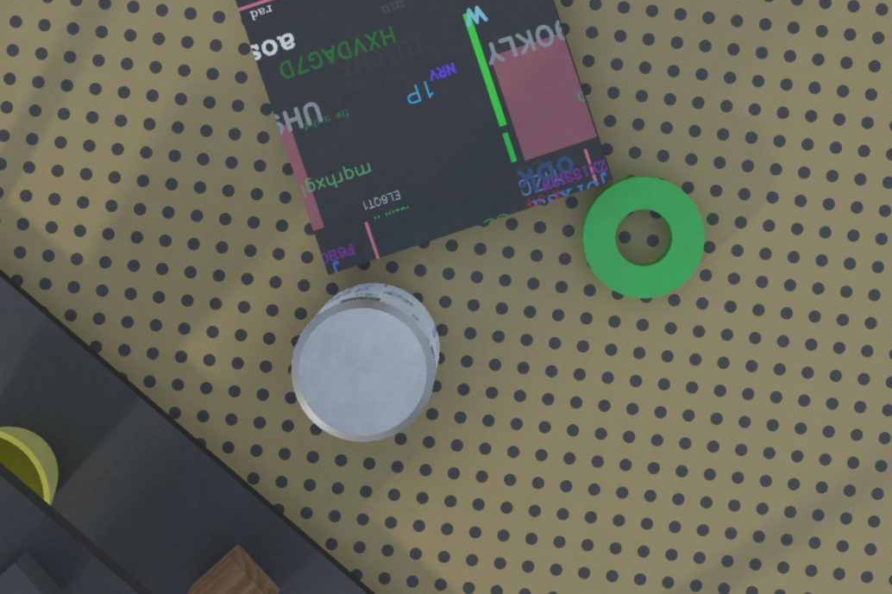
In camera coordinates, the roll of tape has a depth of 114 centimetres.
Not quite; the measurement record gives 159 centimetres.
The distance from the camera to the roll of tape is 159 centimetres.
